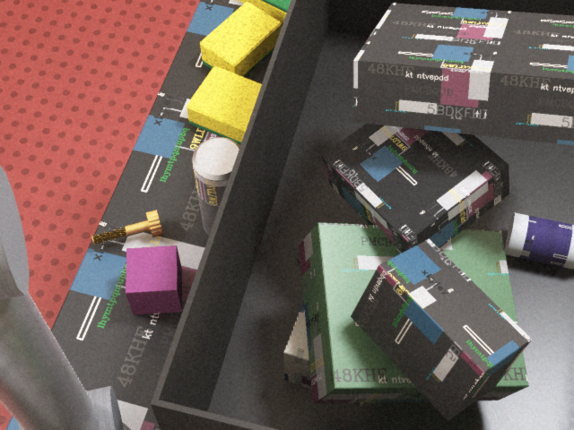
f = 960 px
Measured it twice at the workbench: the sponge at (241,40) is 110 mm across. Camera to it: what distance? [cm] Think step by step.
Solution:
True size = 11.0 cm, as given
Opposite edges: (216, 65), (270, 16)
Apparent size = √((270 − 216)² + (65 − 16)²) = 73 px
Depth = focal length × true size / apparent size = 960 × 11.0 / 73 = 144.7 cm
